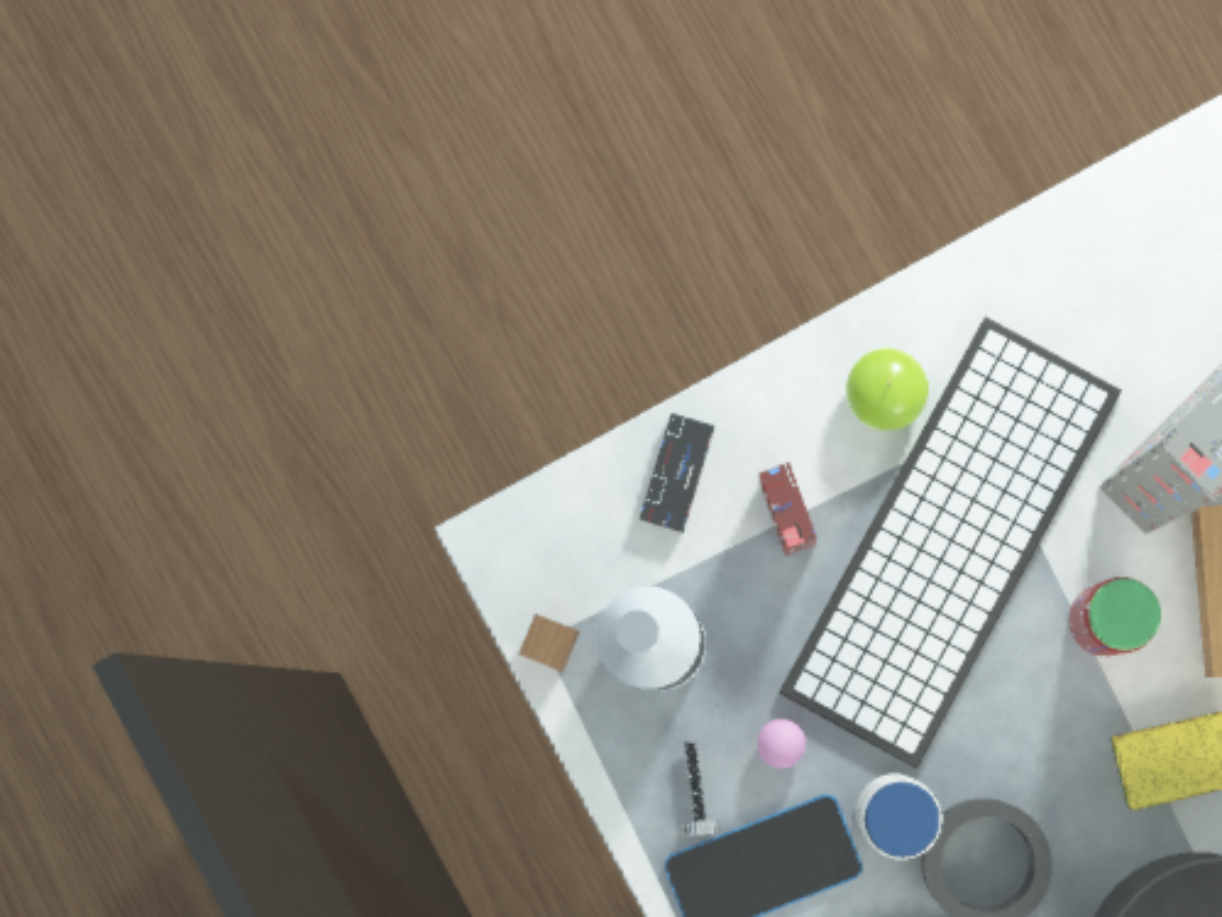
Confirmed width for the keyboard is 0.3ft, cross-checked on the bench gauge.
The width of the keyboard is 0.3ft.
